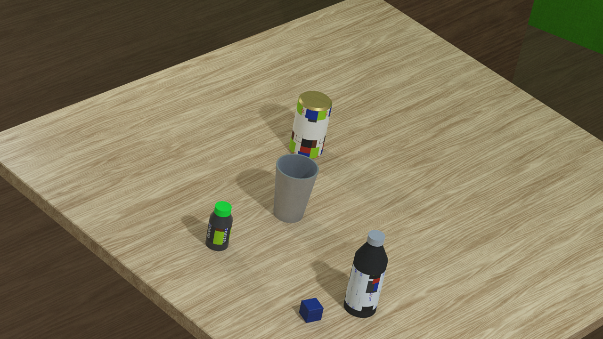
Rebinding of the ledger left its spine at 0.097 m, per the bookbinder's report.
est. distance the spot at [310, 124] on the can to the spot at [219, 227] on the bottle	0.36 m
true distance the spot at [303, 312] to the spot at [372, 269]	0.14 m
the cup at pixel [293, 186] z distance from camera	3.47 m
